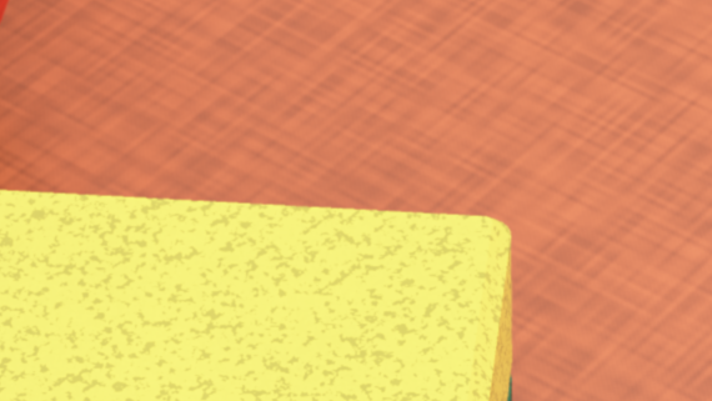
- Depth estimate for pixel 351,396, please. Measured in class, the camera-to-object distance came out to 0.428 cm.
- That 0.428 cm doesn't fit this picture. I'd estimate 0.428 m.
